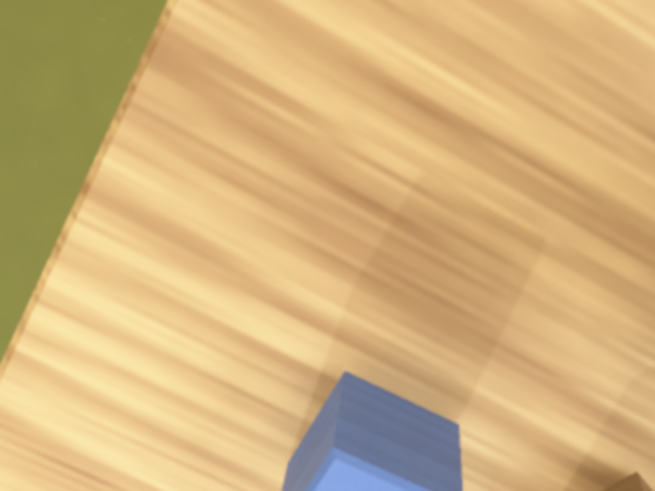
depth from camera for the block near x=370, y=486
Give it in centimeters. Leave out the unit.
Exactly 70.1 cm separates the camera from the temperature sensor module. 17.4
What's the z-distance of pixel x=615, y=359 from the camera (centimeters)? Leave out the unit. 19
